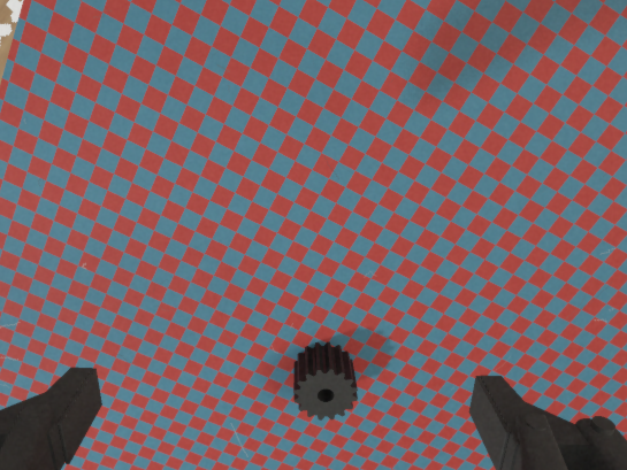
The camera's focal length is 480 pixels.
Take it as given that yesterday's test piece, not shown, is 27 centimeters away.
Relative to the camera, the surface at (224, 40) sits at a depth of 20.4 centimeters.
